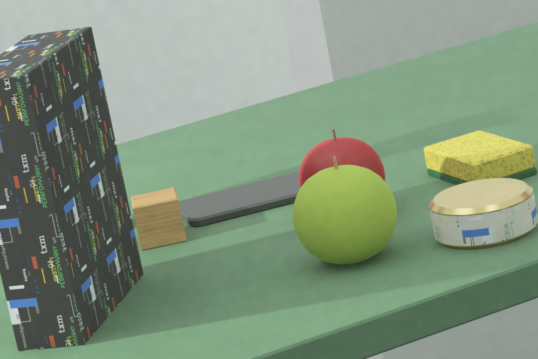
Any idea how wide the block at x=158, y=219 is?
About 0.04 m.

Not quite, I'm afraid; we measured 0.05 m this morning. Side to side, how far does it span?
0.05 m.

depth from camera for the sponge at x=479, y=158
About 2.3 m.

